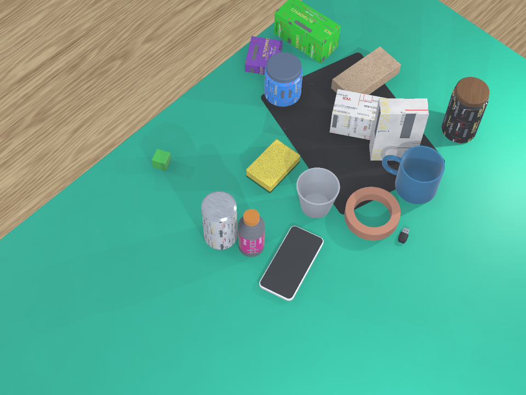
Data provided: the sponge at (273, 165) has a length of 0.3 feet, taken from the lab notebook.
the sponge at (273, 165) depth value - 5.3 feet.
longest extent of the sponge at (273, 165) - 0.3 feet.
